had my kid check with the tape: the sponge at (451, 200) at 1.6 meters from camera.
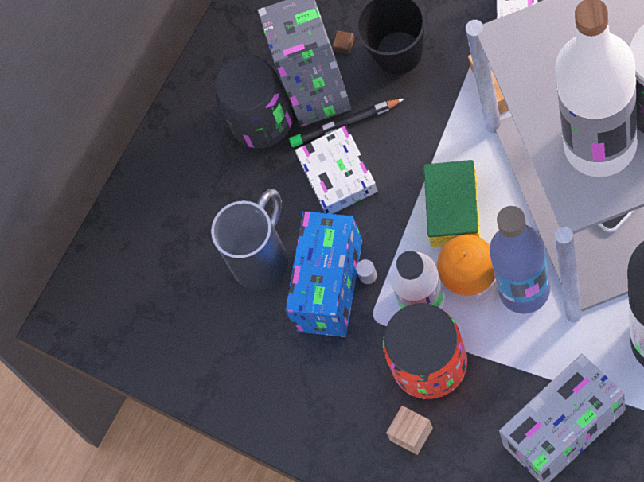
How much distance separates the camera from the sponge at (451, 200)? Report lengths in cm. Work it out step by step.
Distance from the camera ~ 160.0 cm (from the question)
There's nothing to calculate: the depth is 160.0 cm.
